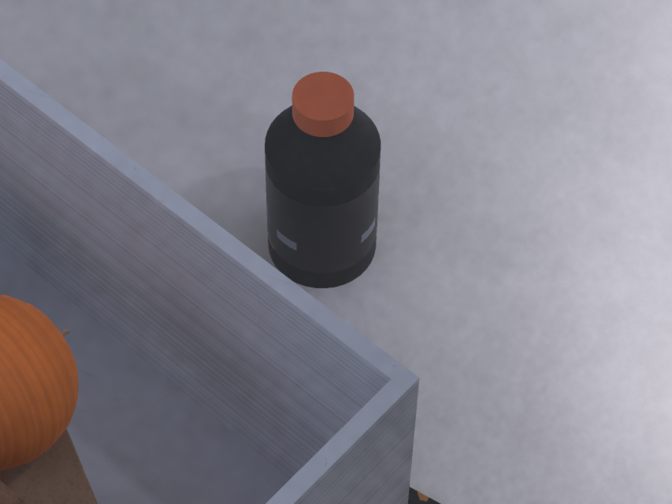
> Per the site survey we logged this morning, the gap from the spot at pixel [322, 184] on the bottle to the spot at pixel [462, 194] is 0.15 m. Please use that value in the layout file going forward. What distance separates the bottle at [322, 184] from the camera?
1.059 m
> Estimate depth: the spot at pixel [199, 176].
1.188 m
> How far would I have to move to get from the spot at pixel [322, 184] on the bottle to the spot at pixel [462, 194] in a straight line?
0.15 m
